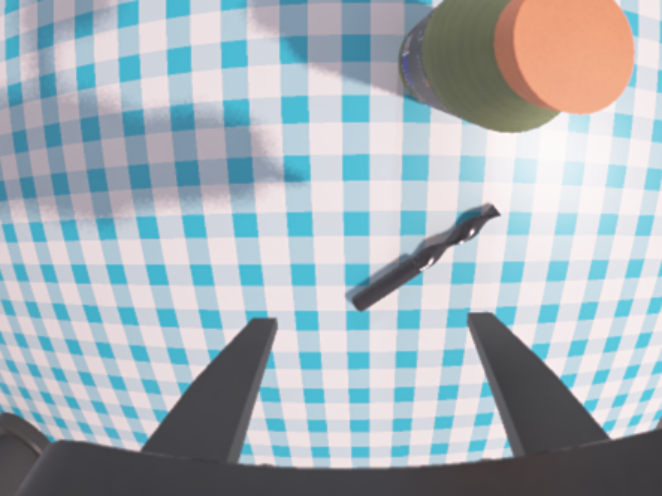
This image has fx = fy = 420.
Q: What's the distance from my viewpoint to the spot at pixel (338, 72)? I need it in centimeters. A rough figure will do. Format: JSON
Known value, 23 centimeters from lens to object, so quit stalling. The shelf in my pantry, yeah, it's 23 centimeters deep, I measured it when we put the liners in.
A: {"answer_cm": 23}
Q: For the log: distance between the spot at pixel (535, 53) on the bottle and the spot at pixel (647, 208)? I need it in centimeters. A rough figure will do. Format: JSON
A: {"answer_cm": 25}
